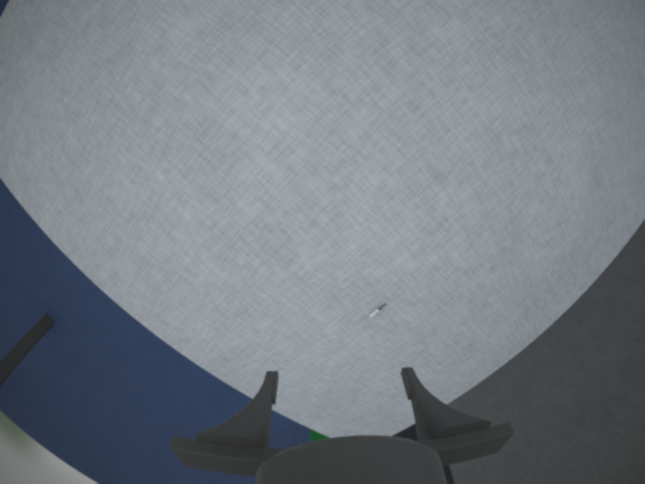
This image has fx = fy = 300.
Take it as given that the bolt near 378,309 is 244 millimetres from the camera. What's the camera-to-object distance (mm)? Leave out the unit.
244
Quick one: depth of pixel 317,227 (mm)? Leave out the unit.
217
